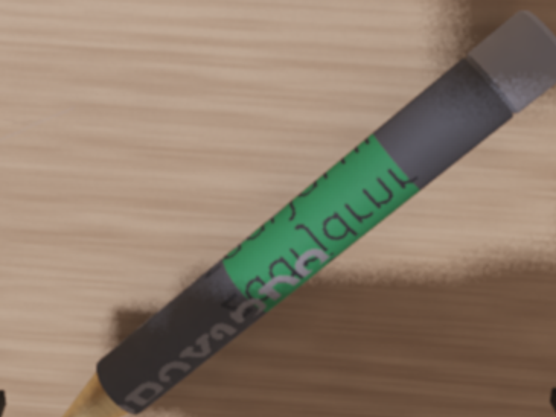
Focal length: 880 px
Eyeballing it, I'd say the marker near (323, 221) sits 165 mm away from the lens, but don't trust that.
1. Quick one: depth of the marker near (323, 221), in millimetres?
171
